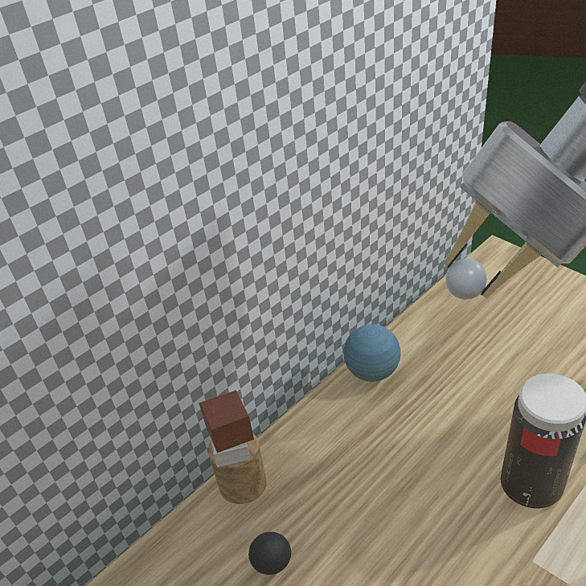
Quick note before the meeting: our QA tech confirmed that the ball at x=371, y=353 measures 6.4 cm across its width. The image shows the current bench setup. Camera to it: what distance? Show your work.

True size ≈ 6.4 cm (as stated)
Endpoints: (343, 352), (399, 352)
Apparent size = 399 - 343 = 56 px
Focal length ≈ 720 px
Depth = focal length · true size / apparent size = 720 · 6.4 / 56 = 82.3 cm
